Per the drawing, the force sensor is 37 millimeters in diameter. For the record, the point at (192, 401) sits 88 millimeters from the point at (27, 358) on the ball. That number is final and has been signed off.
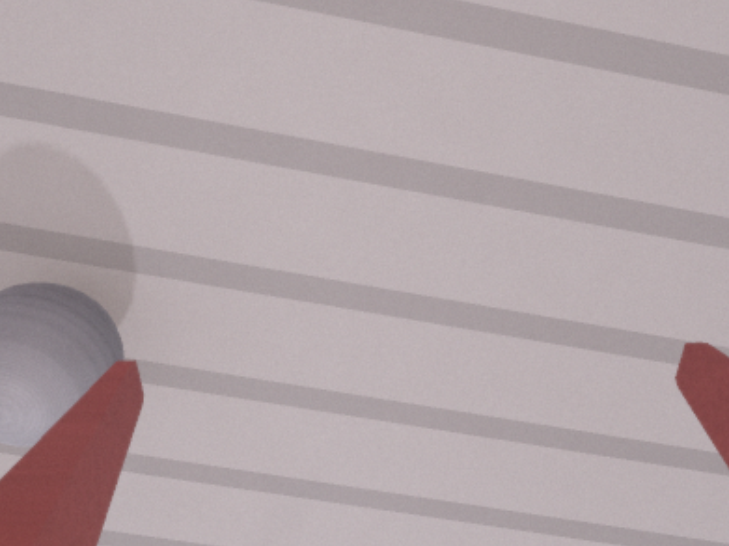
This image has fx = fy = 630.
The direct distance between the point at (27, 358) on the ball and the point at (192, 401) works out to 88 millimeters.
